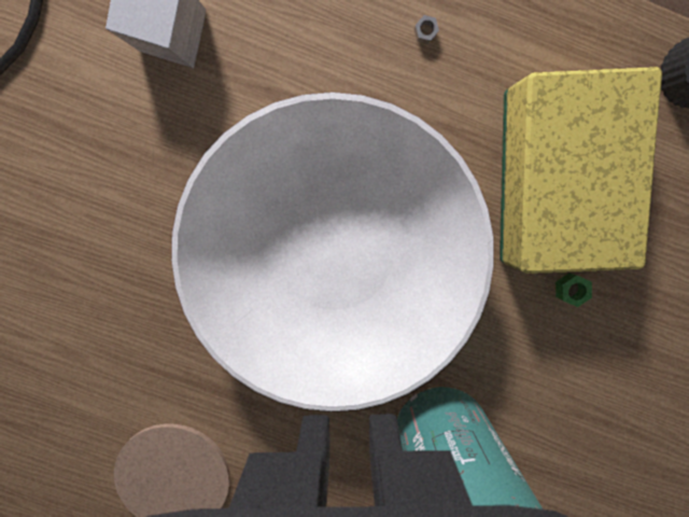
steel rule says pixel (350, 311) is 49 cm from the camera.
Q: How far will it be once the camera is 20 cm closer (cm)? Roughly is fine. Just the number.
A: 29
